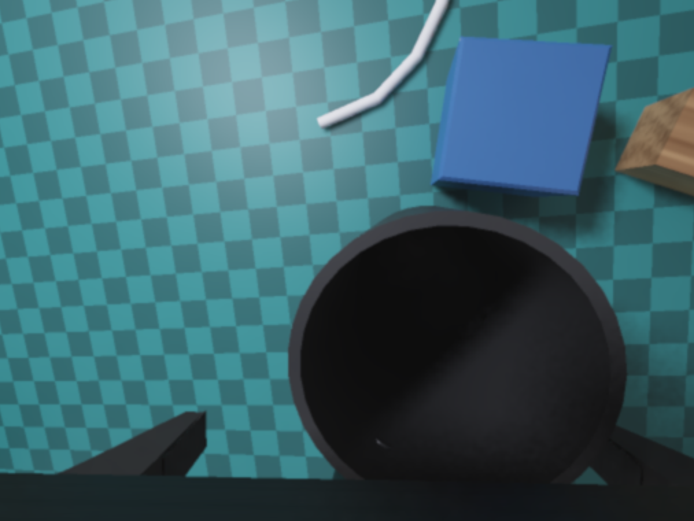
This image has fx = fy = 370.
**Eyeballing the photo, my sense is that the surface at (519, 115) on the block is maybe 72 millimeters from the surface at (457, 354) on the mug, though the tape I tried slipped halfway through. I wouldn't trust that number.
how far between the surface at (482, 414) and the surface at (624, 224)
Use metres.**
0.112 m

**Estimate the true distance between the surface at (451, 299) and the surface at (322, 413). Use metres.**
0.101 m

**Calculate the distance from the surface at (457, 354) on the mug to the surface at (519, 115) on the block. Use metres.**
0.1 m

